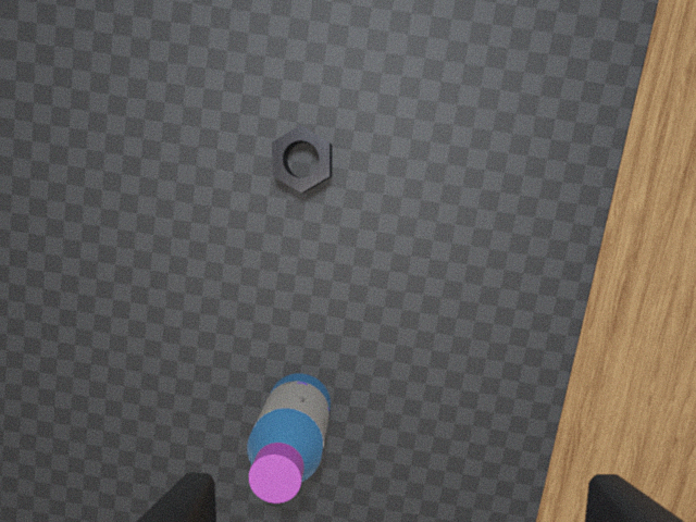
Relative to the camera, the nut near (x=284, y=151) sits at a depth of 32.5 centimeters.
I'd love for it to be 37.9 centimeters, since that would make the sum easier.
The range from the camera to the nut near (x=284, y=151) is 32.5 centimeters.
